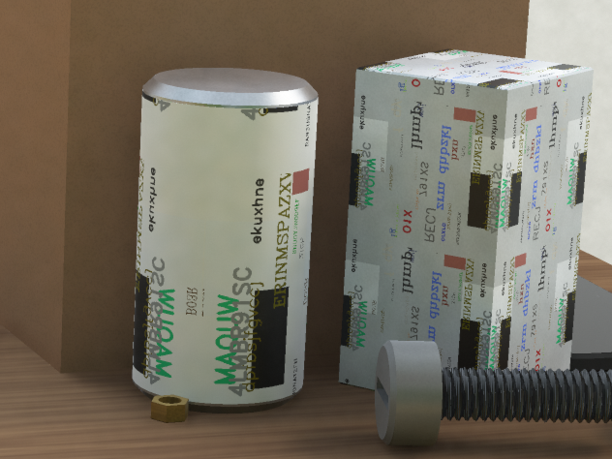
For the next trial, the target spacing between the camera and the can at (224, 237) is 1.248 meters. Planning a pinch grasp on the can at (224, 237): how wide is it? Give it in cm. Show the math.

Distance: about 90.1 cm
Opposite edges: (137, 236), (310, 245)
Size in the image = sqrt((310 - 137)^2 + (245 - 236)^2) = 173 px
Focal length: about 2400 px
Real size = distance * size in the image / focal length = 90.1 * 173 / 2400 = 6.5 cm
